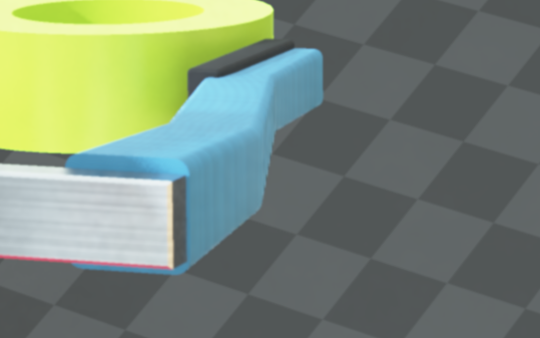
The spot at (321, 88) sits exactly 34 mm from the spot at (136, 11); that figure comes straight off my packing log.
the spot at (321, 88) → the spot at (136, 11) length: 34 mm
